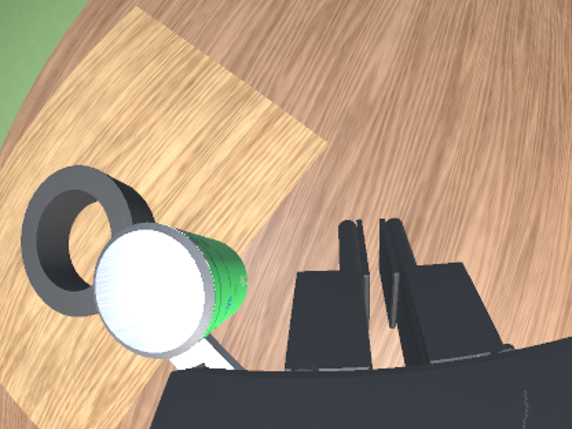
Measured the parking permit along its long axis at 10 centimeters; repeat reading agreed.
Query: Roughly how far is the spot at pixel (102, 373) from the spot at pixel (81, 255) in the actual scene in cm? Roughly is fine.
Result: ~11 centimeters
